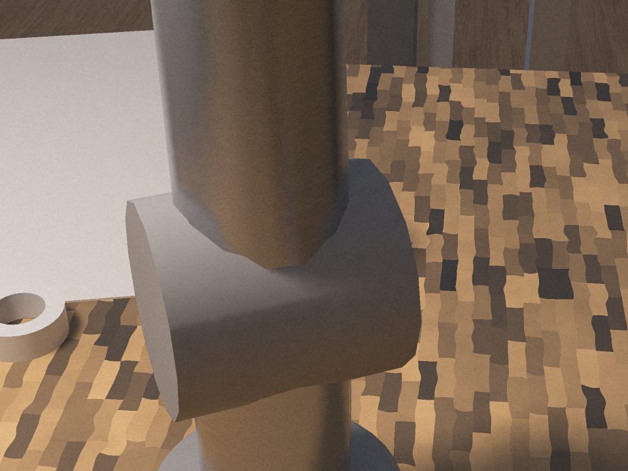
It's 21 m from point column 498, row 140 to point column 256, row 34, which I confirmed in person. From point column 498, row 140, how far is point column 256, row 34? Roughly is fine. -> I think there's been a mix-up: it looks like 21 inches, not 21 m.
